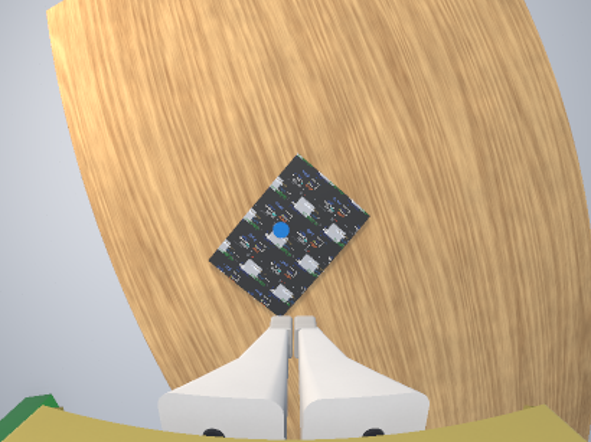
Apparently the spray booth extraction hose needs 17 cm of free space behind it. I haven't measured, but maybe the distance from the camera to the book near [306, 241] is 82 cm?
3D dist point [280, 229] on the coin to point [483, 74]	36 cm.
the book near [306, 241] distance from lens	45 cm.
